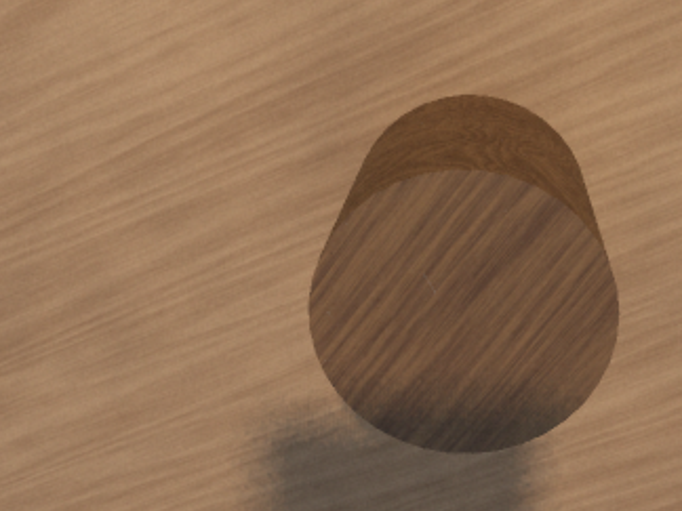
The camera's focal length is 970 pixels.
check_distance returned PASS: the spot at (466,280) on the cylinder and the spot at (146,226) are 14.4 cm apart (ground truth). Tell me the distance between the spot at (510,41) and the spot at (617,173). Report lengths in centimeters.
Straight line: 5.6 cm.
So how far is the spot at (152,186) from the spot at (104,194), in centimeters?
1.7 cm
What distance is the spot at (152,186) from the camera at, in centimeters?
34 cm.
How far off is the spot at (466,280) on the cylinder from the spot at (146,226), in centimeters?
I get 14.4 cm.
